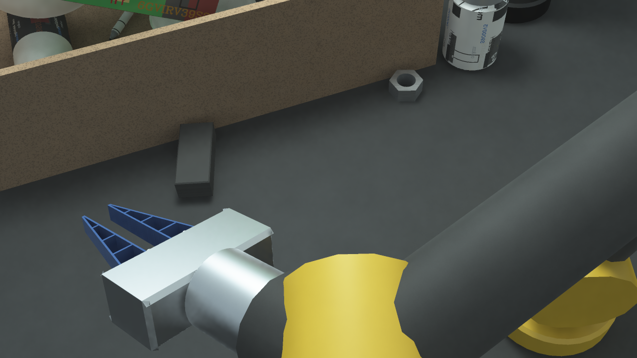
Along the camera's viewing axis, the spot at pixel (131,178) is 86.4cm out.
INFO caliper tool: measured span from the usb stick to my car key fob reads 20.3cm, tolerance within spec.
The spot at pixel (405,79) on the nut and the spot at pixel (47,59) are 44.6cm apart.
